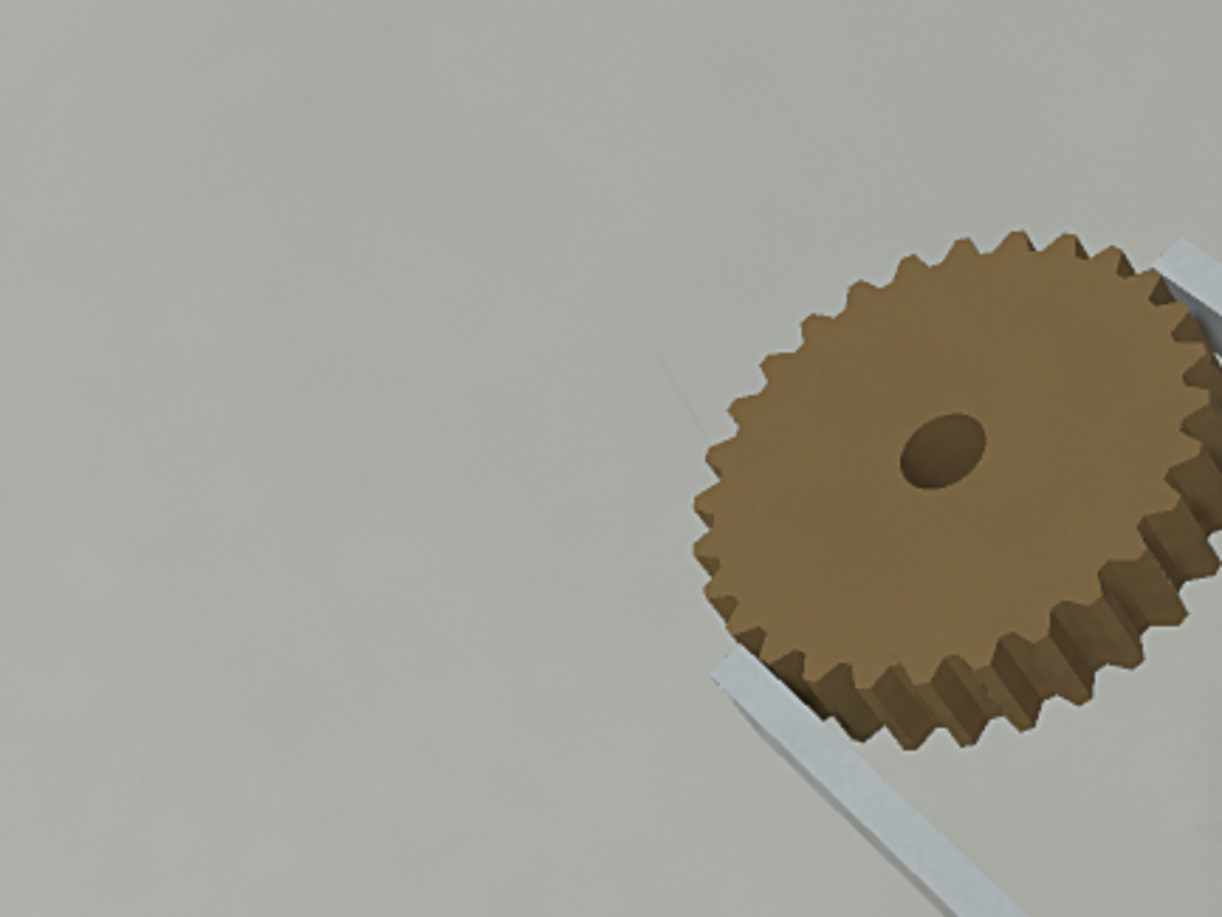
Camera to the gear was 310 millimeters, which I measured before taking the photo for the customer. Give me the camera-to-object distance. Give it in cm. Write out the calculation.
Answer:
Depth ~ 31.0 cm, as given
No estimate is needed, so the answer is 31.0 cm.
